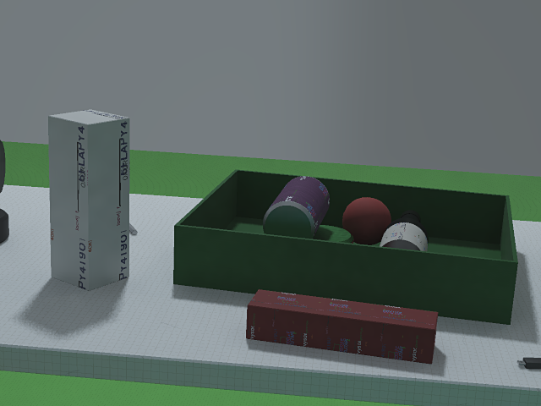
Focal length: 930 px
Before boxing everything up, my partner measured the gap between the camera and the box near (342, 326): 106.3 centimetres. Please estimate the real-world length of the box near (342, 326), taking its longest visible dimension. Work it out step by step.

Distance from the camera = 106.3 cm (your figure)
Edges: (247, 313), (434, 338)
Size in the image = √((434 − 247)² + (338 − 313)²) = 189 px
Real size = distance from the camera × size in the image / focal length = 106.3 × 189 / 930 = 21.6 cm
